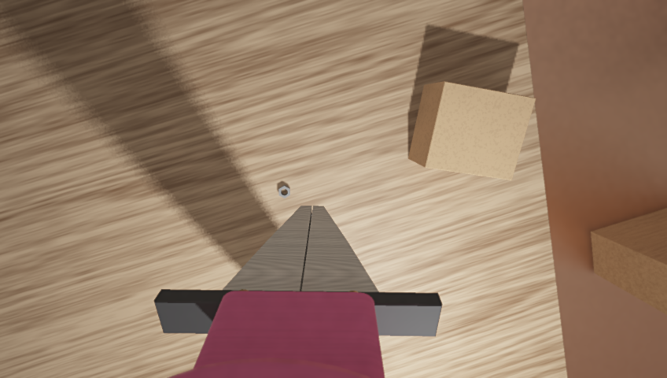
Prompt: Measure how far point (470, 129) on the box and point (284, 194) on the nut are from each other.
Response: 266 millimetres

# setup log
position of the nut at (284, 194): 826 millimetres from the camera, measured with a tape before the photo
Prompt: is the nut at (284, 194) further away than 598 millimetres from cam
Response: Yes

